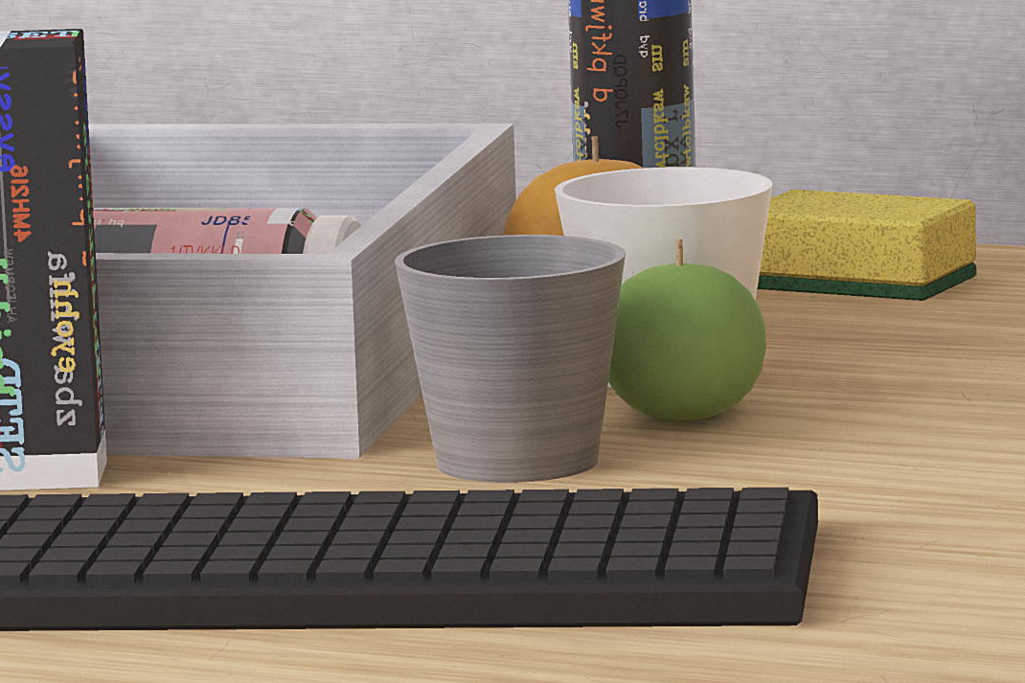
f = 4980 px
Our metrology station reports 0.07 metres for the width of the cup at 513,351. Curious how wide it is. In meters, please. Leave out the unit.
0.07
